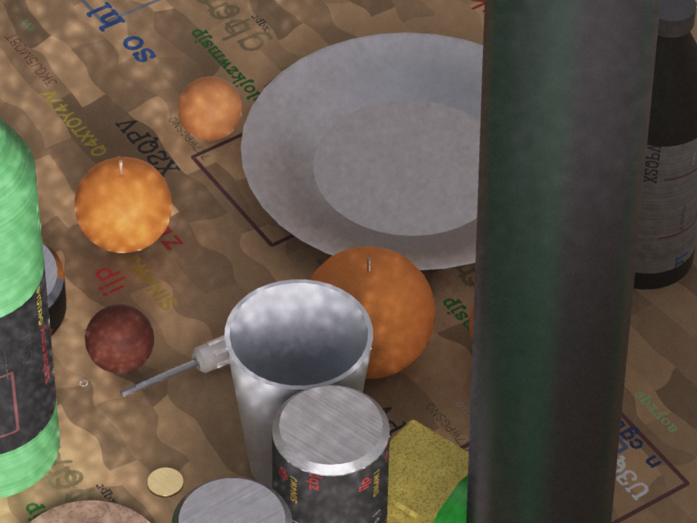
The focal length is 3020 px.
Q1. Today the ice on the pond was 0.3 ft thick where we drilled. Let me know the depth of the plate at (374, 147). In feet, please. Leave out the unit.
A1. 6.6

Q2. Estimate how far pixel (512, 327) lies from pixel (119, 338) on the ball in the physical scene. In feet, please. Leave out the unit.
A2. 1.6

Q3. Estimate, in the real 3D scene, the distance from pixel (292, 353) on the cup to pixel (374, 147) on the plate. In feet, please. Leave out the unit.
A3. 0.8

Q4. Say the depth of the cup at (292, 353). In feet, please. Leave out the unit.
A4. 5.9

